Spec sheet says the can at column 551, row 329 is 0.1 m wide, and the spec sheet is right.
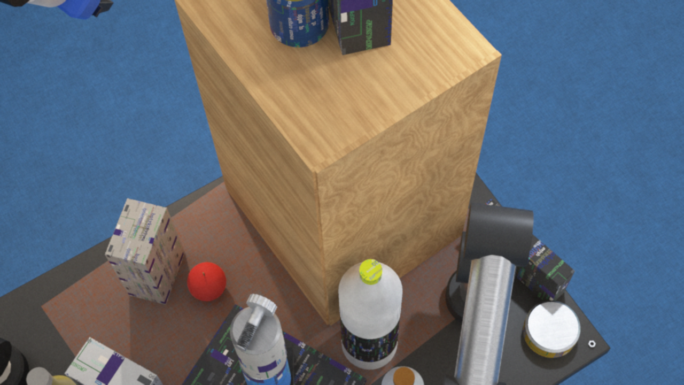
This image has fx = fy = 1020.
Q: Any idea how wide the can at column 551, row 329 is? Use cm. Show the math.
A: True size ≈ 10.0 cm (from the question)
Answer: 10.0 cm
